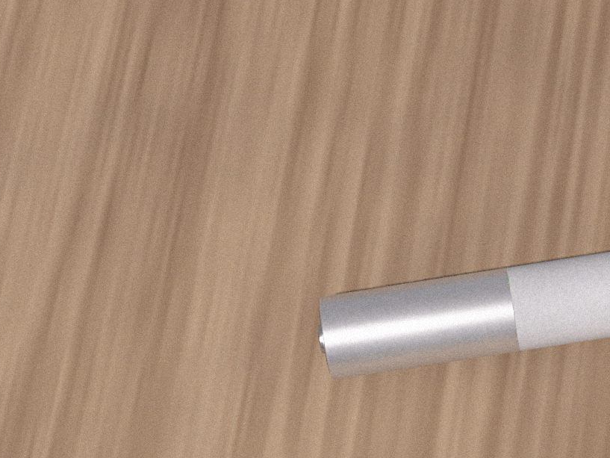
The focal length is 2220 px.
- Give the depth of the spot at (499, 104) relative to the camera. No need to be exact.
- approximately 51 centimetres
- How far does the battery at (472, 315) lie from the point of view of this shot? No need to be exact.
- approximately 47 centimetres
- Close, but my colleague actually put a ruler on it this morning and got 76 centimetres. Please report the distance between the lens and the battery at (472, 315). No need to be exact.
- 76 centimetres
